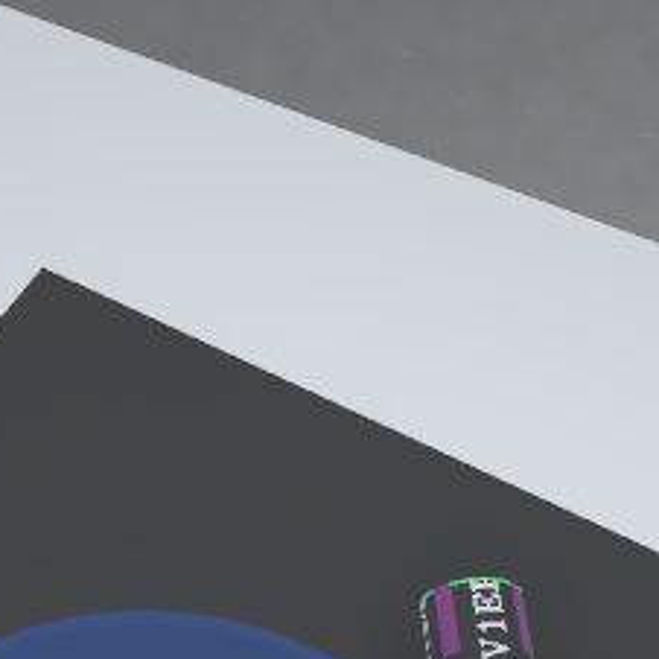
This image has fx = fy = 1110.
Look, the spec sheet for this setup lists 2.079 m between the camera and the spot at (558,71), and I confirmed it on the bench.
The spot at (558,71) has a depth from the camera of 2.079 m.
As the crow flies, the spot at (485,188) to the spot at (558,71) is 1.644 m.
